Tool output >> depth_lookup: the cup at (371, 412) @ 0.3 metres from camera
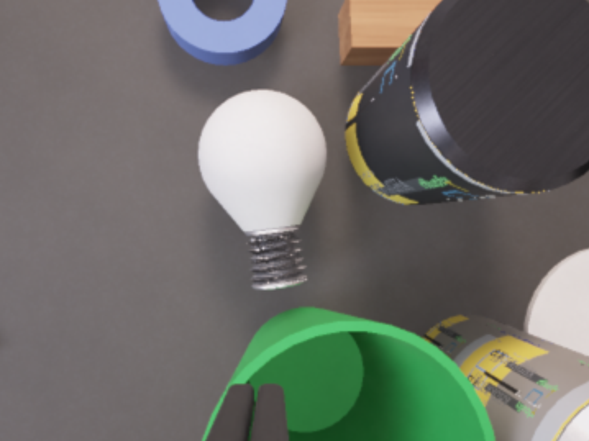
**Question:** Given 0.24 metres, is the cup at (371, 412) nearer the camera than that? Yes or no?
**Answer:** No.

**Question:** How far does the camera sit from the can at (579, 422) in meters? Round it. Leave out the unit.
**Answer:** 0.18

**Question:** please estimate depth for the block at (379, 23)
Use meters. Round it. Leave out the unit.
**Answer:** 0.29

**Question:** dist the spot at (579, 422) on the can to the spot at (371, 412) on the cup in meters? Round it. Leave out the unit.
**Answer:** 0.14

